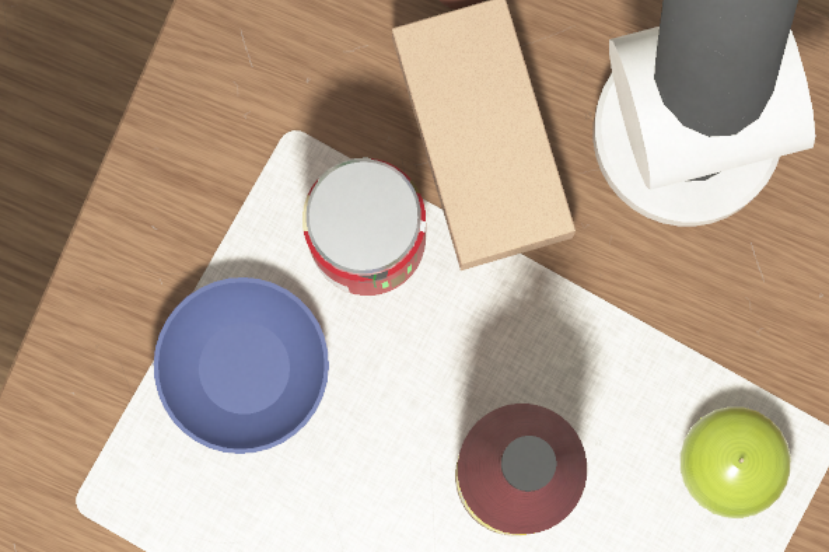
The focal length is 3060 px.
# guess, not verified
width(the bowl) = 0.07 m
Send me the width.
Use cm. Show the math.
Depth ≈ 196.0 cm
Edge pixels: (179, 427), (303, 303)
Apparent span = sqrt((303 - 179)^2 + (427 - 303)^2) = 175 px
True span = depth * apparent span / focal length = 196.0 * 175 / 3060 = 11.2 cm
